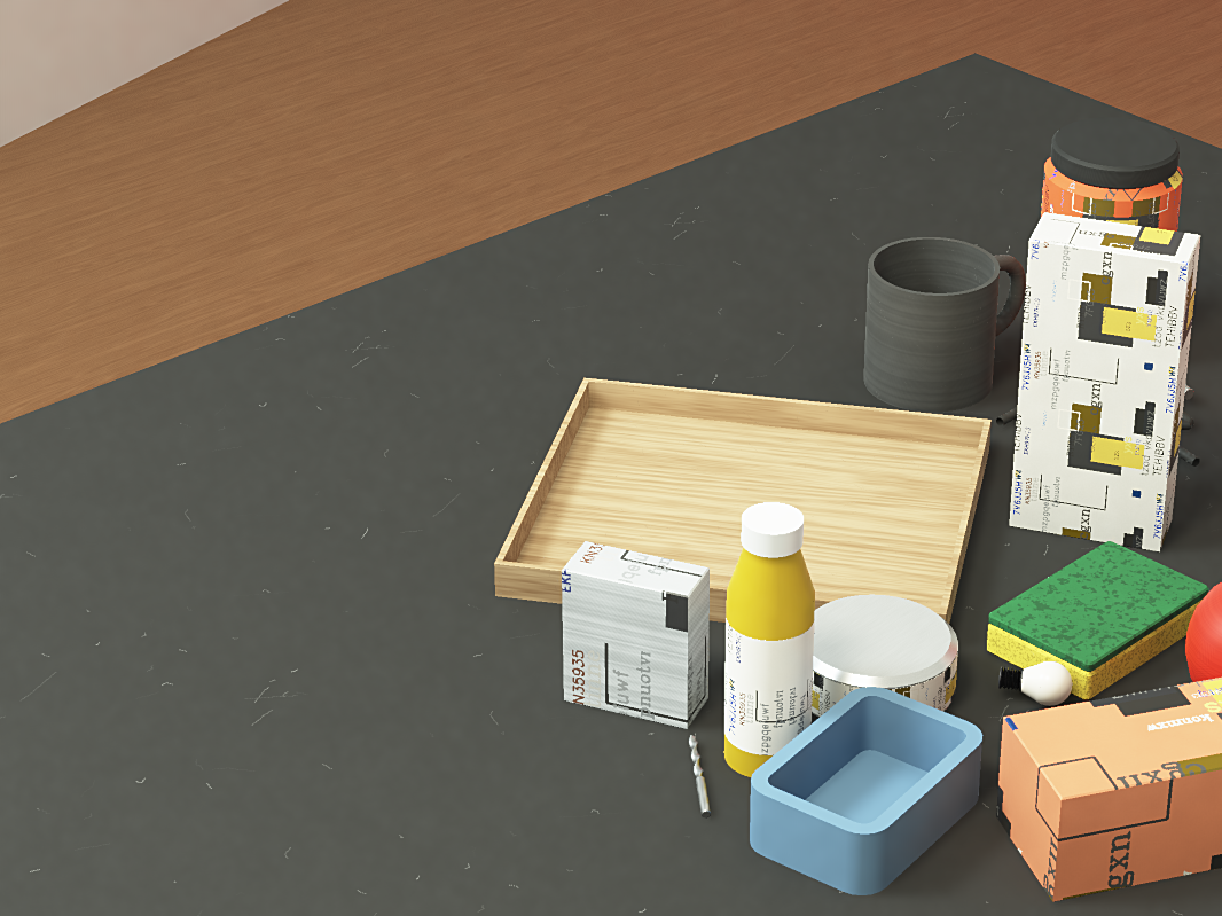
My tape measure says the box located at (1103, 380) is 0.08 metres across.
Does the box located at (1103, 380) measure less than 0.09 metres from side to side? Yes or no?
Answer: yes
